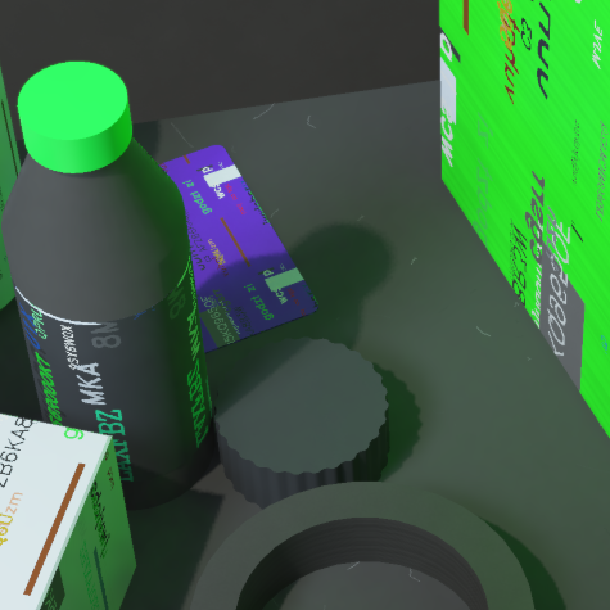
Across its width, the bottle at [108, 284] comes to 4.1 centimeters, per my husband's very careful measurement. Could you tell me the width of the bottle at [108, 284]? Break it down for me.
True span ≈ 4.1 cm (as stated)
Answer: 4.1 cm
